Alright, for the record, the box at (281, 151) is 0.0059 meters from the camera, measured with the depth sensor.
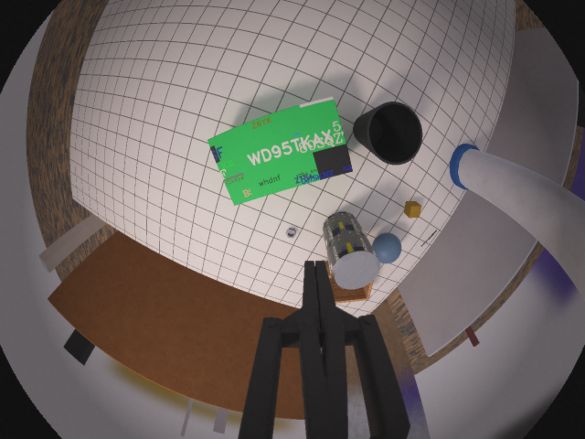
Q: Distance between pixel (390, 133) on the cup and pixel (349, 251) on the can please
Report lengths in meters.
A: Roughly 0.179 meters.
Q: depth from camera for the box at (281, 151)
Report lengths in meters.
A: 0.0059 meters can't be right. It looks like about 0.217 meters.
